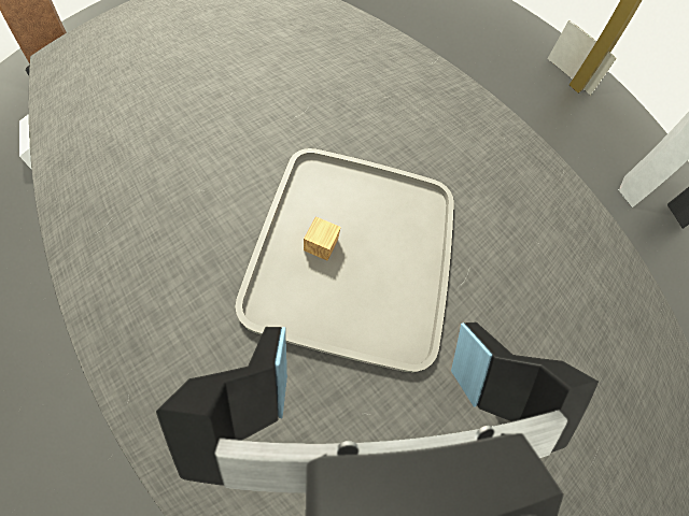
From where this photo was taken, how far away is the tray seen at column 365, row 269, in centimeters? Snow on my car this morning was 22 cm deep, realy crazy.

31.1

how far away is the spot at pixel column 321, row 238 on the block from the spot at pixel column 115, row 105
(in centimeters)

39.9

